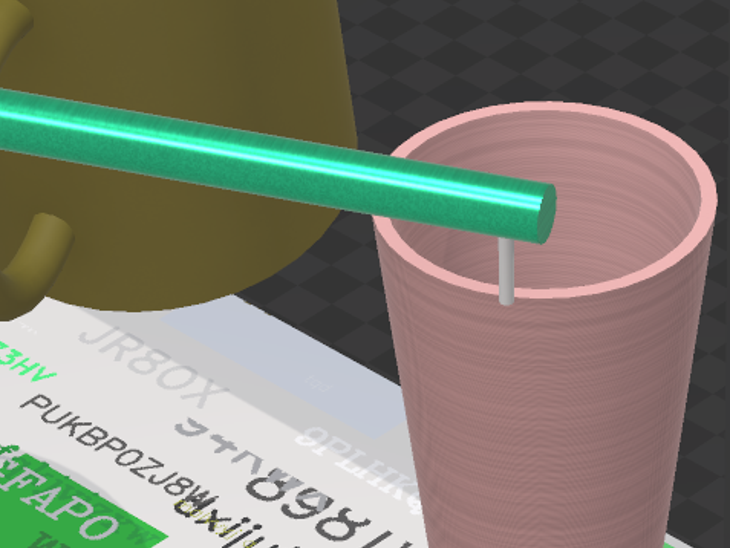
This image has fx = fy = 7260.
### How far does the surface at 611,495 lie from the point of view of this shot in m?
1.39 m.

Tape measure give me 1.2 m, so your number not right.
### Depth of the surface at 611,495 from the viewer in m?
1.2 m.

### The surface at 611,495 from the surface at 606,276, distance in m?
0.04 m.

